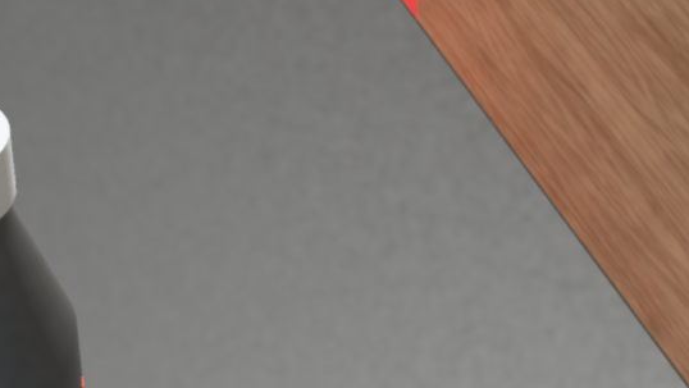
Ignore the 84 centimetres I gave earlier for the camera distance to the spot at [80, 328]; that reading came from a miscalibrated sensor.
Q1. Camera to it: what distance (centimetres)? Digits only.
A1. 80.8

